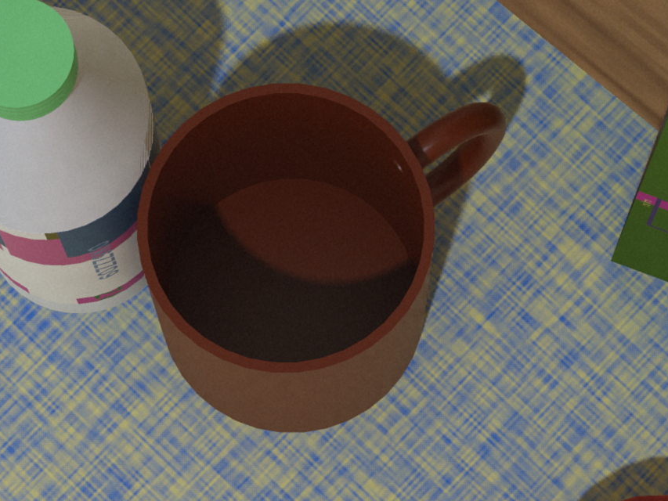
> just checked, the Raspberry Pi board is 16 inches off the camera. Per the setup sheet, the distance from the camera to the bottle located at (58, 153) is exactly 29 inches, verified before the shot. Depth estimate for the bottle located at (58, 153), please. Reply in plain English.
It's 29 inches away.
